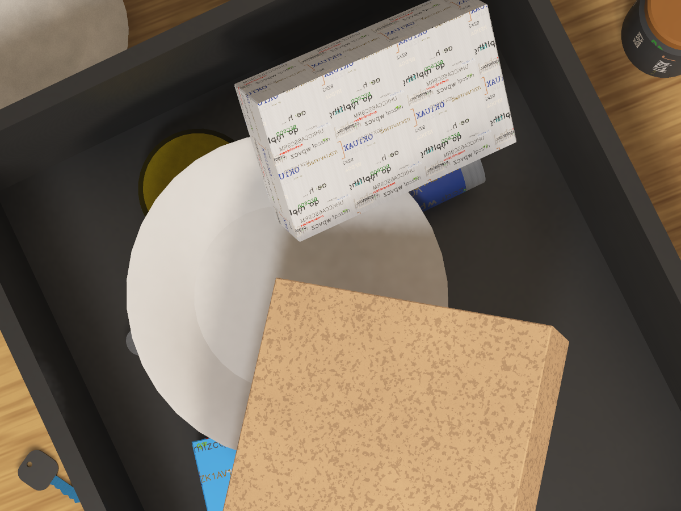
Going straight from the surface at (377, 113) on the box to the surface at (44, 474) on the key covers 37 cm.
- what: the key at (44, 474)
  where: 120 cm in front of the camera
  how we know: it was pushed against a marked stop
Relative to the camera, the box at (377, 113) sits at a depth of 106 cm.
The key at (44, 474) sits 120 cm from the camera.
